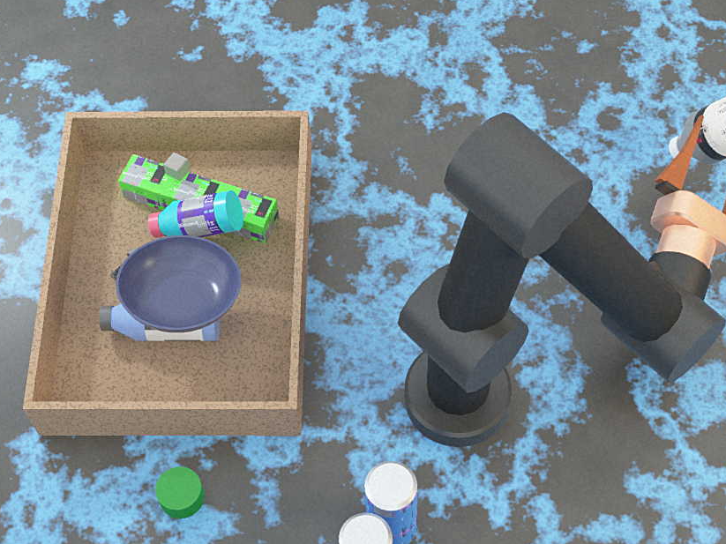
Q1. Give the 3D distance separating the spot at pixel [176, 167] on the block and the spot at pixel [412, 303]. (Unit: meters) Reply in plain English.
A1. The distance is about 0.42 m.

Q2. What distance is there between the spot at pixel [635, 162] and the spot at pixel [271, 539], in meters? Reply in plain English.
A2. Around 0.66 m.

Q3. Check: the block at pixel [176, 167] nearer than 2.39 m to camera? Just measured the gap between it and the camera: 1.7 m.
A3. Yes.

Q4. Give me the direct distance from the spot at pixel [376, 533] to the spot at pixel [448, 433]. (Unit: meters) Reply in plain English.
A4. It comes to 0.2 m.

